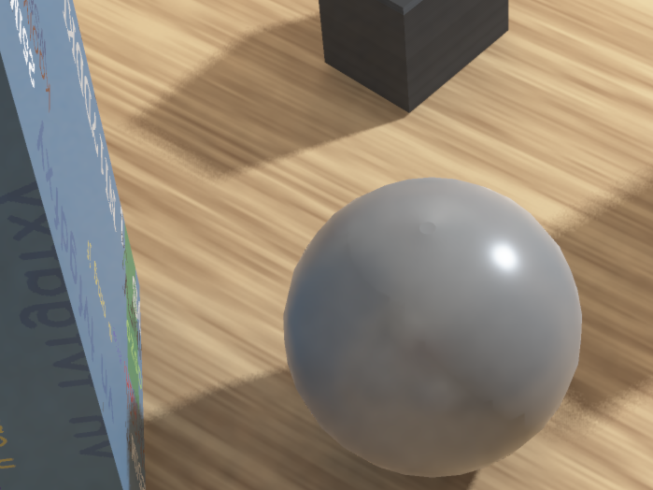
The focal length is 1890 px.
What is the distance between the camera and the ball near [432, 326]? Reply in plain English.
The ball near [432, 326] sits about 39 cm away.
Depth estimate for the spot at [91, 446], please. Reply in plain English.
Looks like 38.5 cm.
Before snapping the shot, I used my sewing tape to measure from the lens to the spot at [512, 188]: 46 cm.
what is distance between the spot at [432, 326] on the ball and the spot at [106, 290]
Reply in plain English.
6.7 cm
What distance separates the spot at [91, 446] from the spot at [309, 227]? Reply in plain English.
It comes to 11.4 cm.
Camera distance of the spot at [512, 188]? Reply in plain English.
According to the information above, 46 cm.
